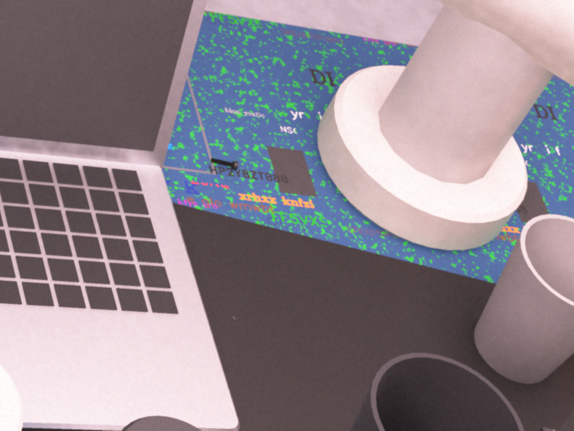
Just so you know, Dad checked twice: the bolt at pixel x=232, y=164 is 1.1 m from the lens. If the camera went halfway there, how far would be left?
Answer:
0.55 m.
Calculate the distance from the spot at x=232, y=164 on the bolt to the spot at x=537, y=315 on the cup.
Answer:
0.186 m.
